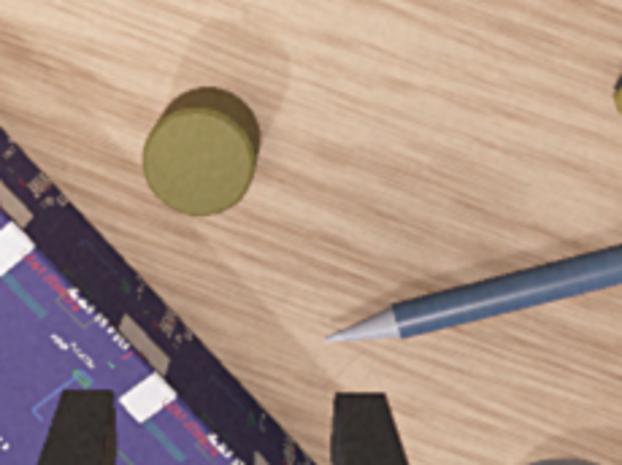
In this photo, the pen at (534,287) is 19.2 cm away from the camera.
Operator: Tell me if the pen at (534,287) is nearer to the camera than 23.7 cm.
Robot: Yes.
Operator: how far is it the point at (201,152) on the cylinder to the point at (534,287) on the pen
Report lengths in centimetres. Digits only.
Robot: 7.6
